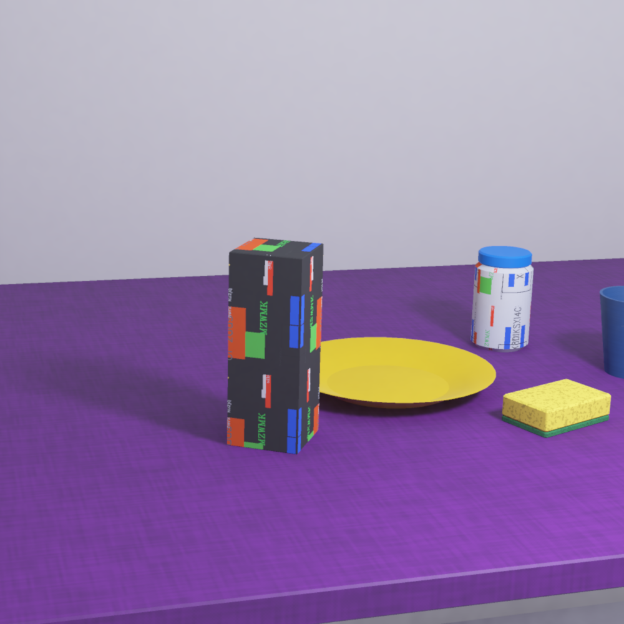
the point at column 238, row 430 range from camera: 126 cm.
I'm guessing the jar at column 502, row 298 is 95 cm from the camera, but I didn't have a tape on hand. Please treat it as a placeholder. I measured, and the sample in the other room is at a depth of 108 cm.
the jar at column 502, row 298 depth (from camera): 157 cm.
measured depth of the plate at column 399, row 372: 149 cm.
